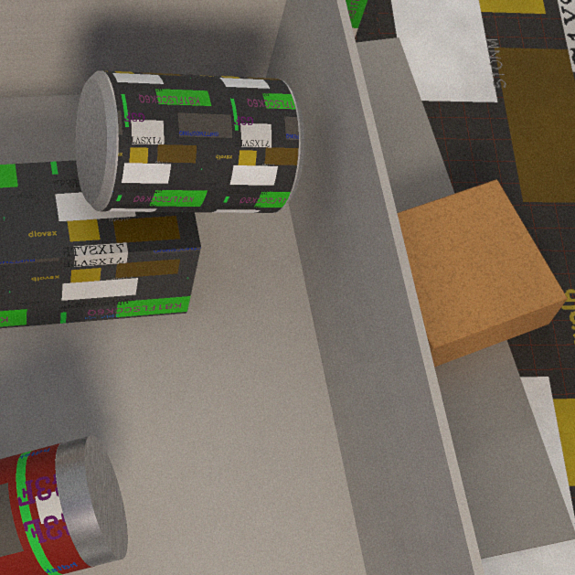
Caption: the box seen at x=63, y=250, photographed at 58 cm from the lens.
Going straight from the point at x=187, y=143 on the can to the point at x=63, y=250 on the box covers 6.9 cm.
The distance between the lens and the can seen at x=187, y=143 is 55.4 cm.
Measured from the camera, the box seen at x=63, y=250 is 58 cm away.
